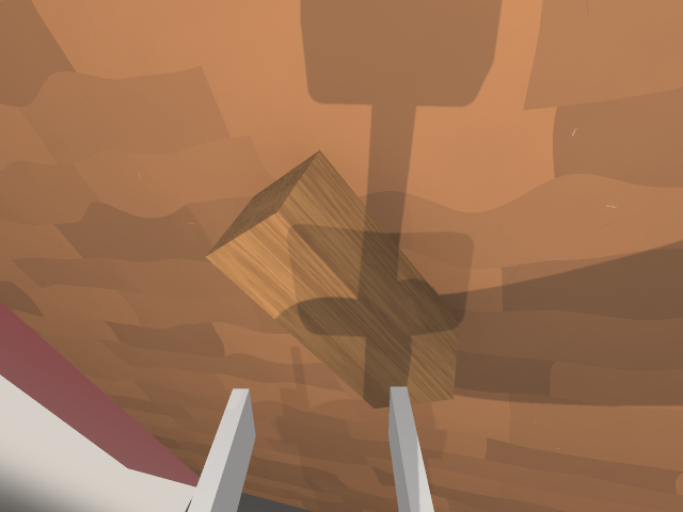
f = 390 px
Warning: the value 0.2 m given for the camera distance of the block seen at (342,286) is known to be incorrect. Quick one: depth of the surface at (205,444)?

0.532 m

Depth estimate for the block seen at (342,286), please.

0.159 m

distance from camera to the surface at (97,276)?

0.311 m

